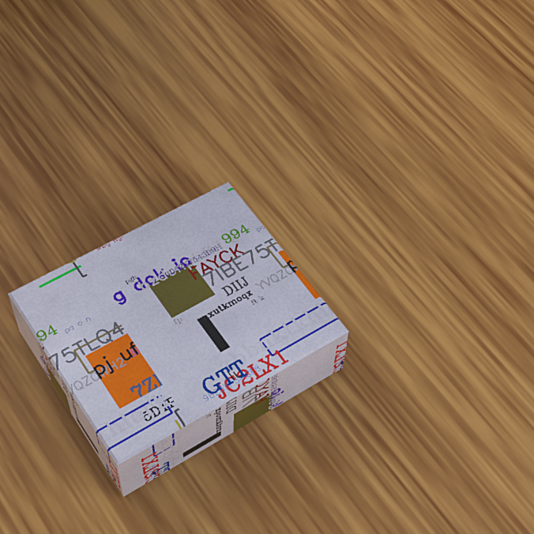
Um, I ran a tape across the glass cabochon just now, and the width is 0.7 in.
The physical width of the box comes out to 3.5 in.
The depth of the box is 14.3 in.
